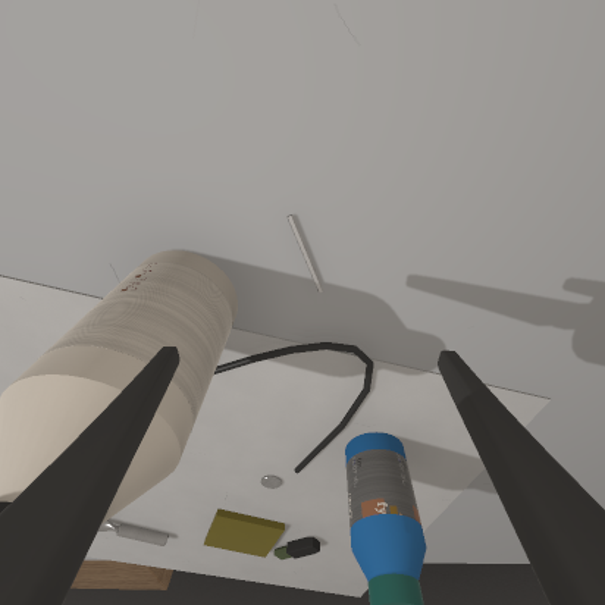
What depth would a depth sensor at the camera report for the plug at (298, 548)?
Roughly 13.4 inches

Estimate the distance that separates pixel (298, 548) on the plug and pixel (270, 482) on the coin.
Roughly 4.4 inches

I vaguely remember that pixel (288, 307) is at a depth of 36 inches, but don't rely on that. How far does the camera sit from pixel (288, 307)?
Roughly 7.9 inches

